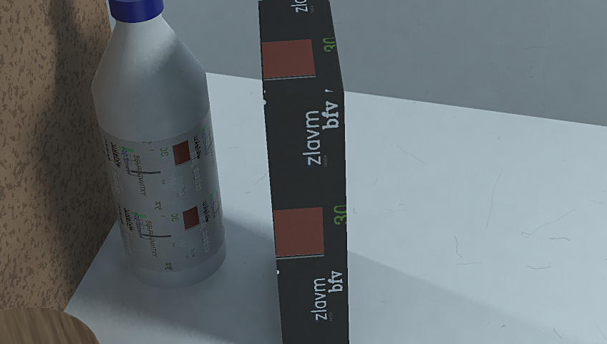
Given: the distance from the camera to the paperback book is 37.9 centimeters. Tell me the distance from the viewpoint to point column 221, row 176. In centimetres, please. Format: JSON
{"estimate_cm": 75.6}

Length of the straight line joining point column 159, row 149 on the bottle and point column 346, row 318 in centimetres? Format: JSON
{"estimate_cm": 14.7}

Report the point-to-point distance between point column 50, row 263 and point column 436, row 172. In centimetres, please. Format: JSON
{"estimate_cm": 28.6}

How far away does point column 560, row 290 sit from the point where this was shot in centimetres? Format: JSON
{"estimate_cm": 65.2}

